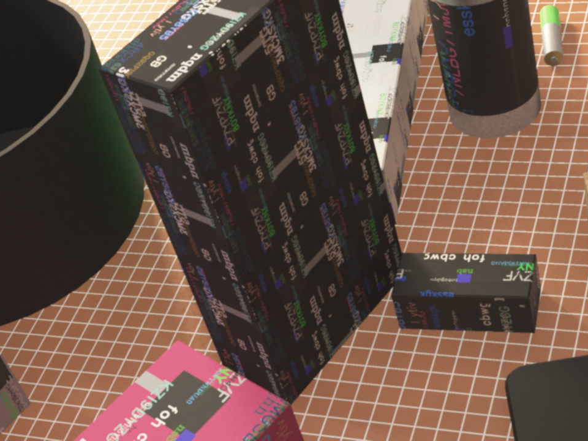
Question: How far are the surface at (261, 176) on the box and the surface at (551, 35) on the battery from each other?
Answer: 26.3 cm

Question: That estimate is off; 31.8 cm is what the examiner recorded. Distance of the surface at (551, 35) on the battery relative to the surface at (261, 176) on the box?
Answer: 31.8 cm

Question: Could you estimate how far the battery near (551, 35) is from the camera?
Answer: 81.5 cm

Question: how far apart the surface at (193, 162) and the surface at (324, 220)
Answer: 10.8 cm

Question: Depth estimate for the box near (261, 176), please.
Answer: 57.7 cm

